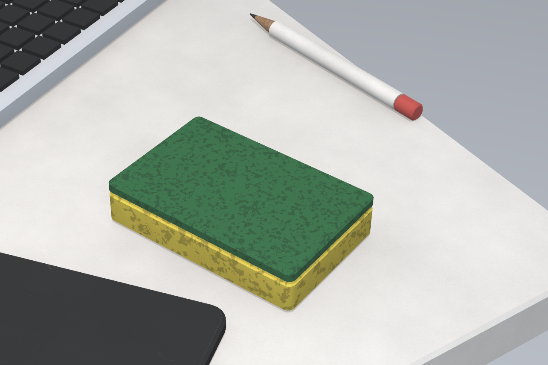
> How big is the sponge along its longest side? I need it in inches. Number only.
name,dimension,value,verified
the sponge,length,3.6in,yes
3.6
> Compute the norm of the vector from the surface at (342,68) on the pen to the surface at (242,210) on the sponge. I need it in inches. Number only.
5.1
